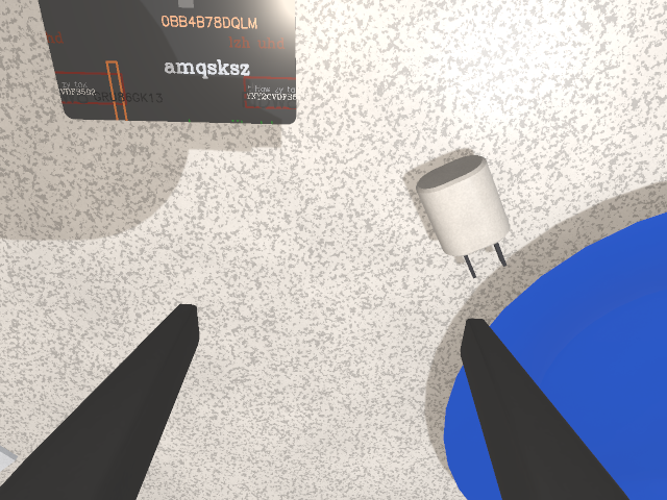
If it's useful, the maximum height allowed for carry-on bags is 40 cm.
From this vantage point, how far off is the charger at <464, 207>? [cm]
18.1
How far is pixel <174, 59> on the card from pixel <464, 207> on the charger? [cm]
11.6
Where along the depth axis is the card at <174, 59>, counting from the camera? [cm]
17.5
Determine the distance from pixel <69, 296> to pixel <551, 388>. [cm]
23.1
